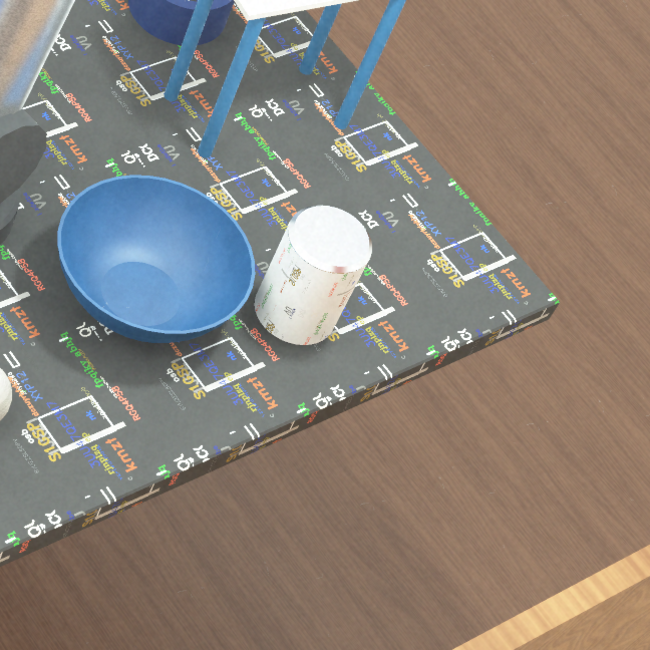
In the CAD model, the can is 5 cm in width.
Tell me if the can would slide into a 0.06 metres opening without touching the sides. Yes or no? yes
